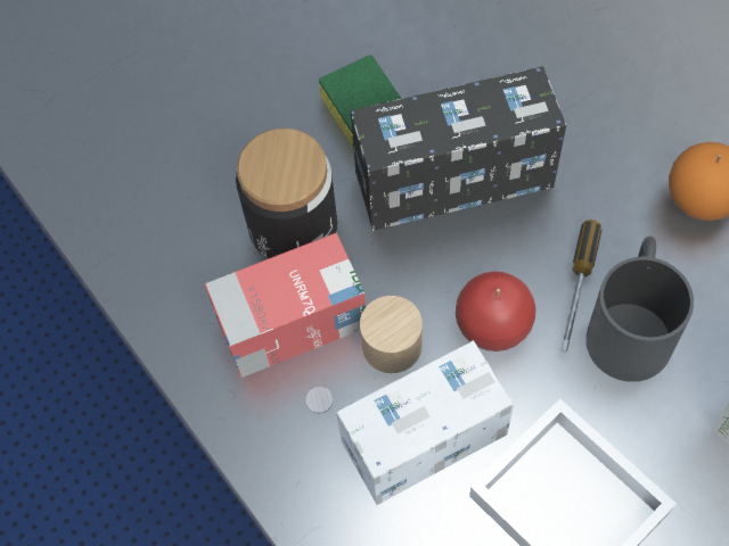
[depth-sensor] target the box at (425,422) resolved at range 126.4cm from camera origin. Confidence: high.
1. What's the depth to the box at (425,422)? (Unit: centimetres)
It's 126.4cm away.
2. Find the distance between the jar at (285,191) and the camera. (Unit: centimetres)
134.2cm.
